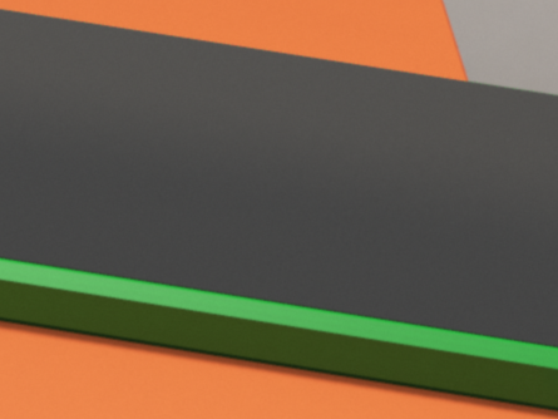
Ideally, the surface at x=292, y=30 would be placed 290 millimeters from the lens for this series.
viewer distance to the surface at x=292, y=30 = 357 millimeters
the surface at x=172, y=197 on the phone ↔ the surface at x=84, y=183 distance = 11 millimeters
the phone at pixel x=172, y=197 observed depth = 288 millimeters
